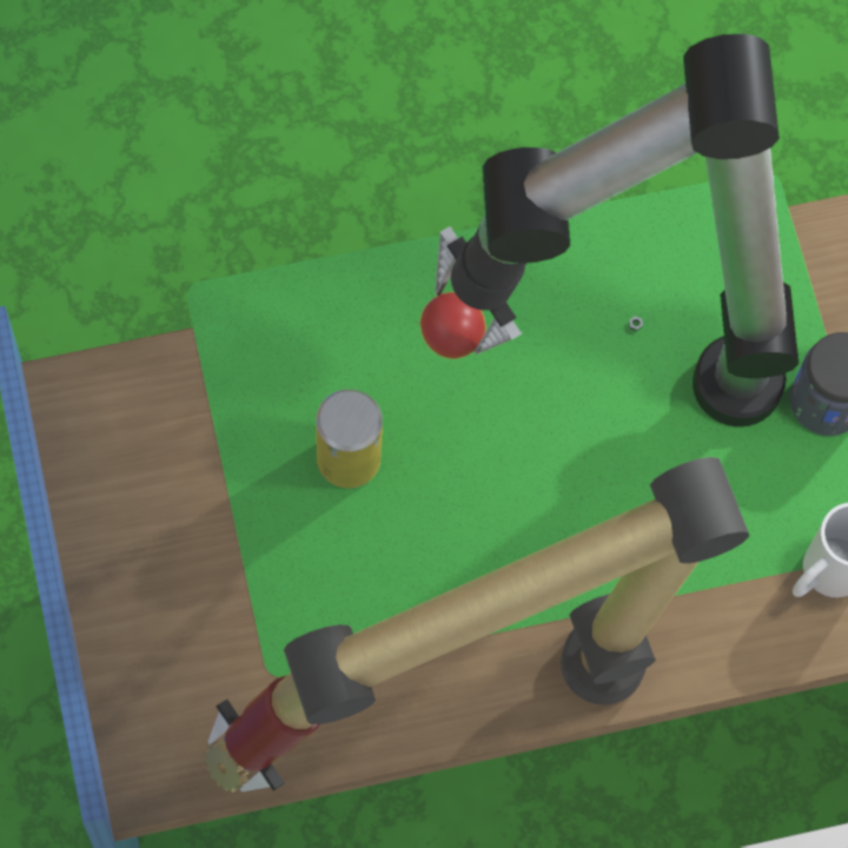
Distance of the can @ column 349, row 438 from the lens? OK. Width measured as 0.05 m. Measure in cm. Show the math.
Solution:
Real span ~ 5.0 cm (given)
Endpoints: (317, 438), (381, 438)
Span in the image = 381 - 317 = 64 px
Focal length ~ 2660 px
Distance from the camera = focal length * real span / span in the image = 2660 * 5.0 / 64 = 207.8 cm
